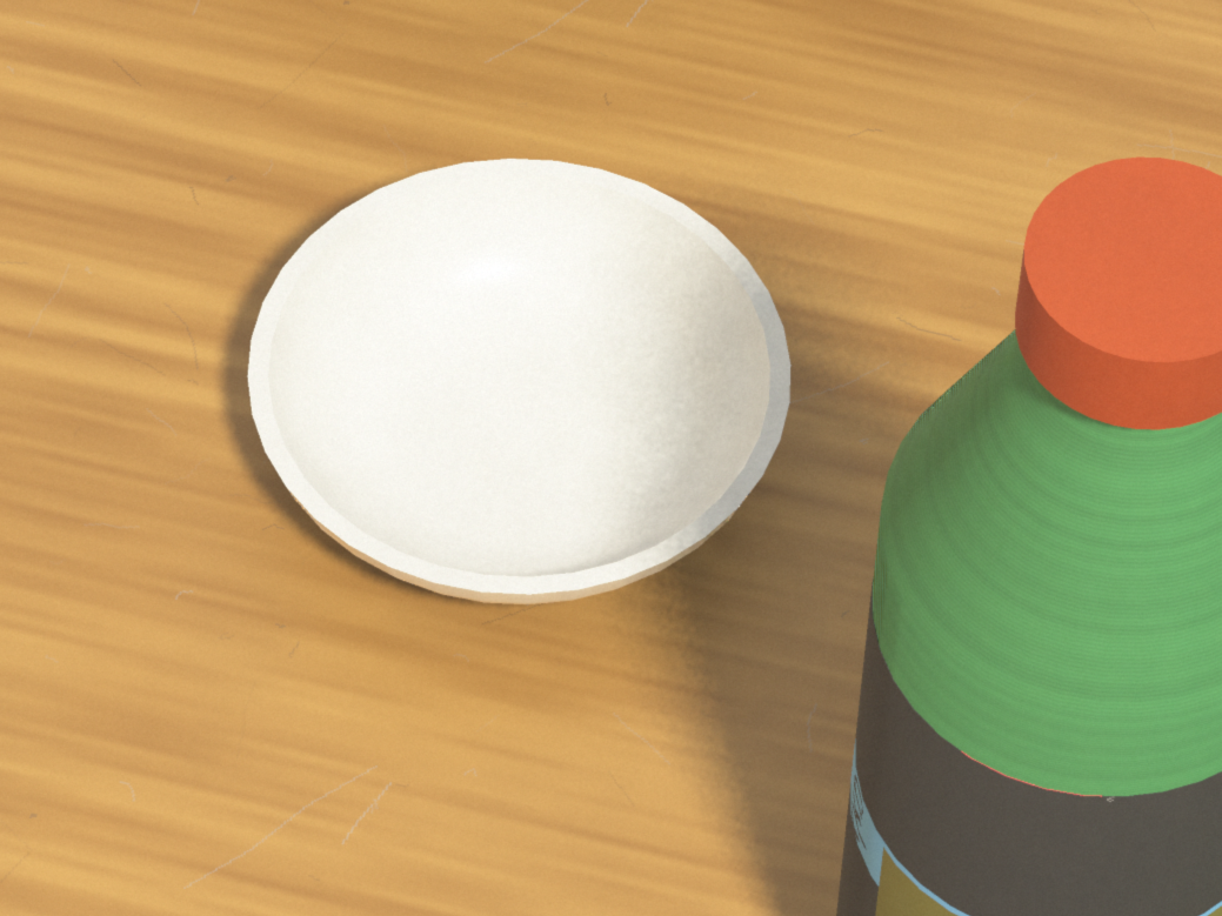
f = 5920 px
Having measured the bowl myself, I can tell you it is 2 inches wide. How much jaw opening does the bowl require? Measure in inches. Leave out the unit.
2
